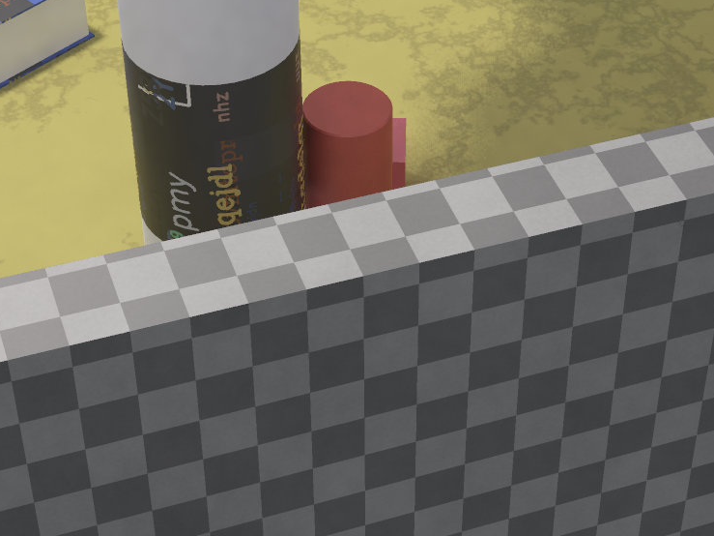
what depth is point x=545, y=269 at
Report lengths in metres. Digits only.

0.338

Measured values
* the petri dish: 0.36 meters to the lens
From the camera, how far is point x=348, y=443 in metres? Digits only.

0.352

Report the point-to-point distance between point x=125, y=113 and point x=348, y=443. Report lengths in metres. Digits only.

0.455

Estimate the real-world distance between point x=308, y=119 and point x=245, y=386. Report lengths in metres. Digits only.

0.344

